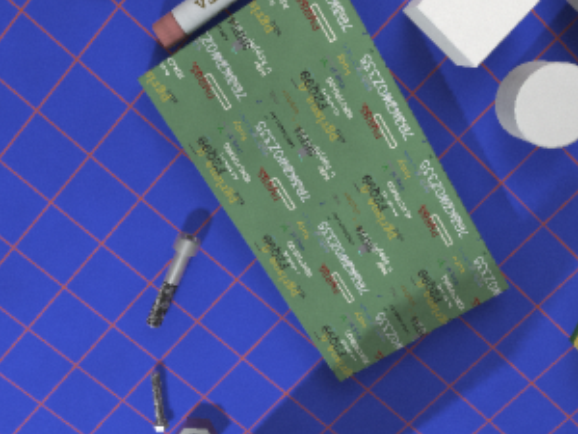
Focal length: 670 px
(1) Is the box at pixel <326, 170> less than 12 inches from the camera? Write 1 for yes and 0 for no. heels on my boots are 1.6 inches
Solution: 0
